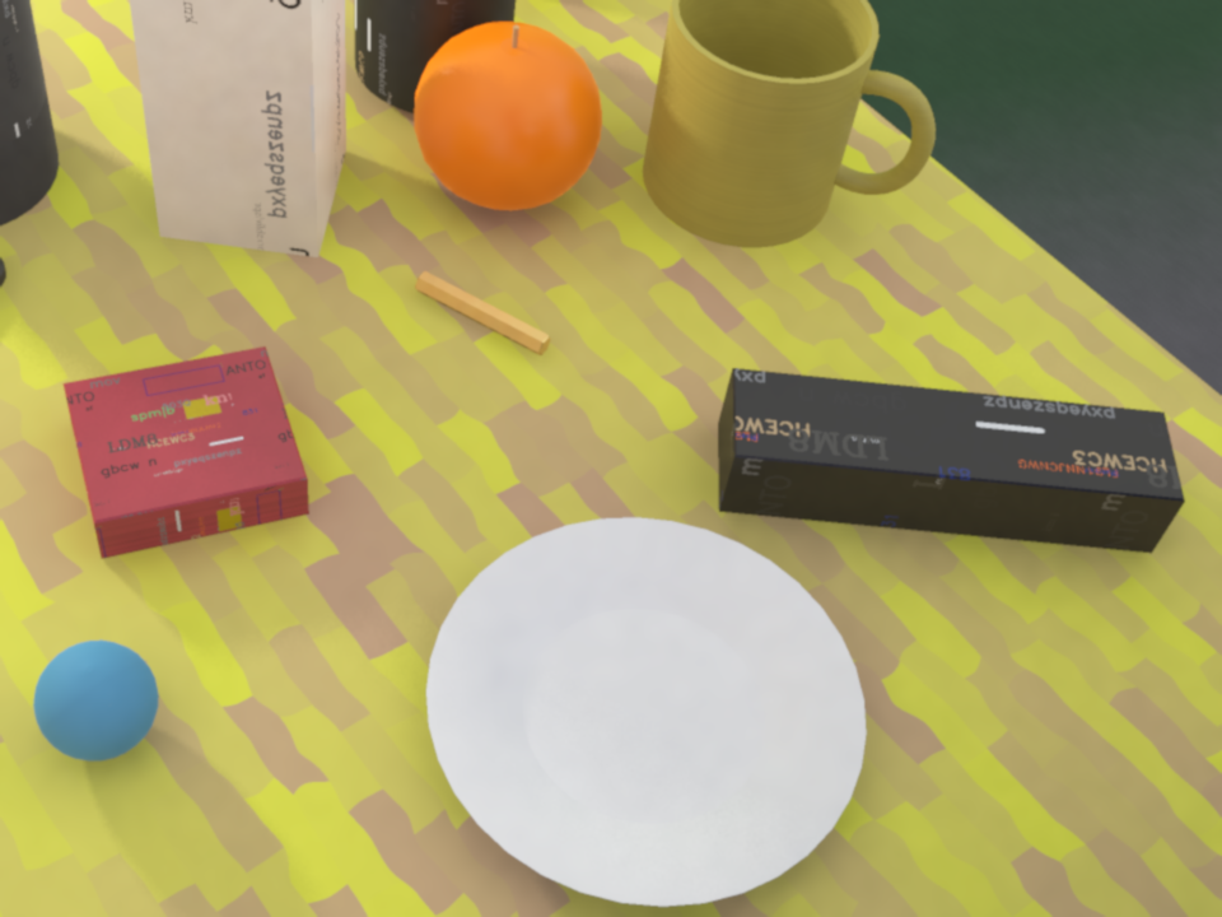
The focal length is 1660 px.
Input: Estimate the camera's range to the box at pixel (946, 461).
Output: 641 millimetres
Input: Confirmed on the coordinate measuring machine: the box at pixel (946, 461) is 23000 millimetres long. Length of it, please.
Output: 23000 millimetres can't be right. It looks like about 181 millimetres.
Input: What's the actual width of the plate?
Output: 155 millimetres
